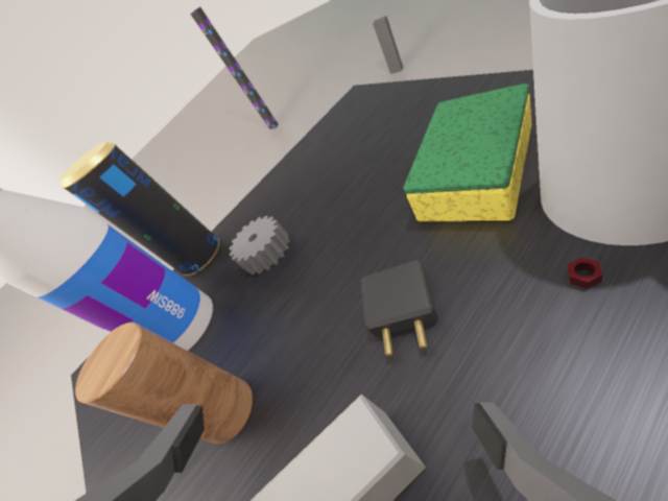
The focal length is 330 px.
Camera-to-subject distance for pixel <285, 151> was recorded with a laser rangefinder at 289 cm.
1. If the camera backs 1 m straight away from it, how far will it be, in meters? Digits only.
3.89
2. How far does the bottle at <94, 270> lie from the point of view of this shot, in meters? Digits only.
0.288
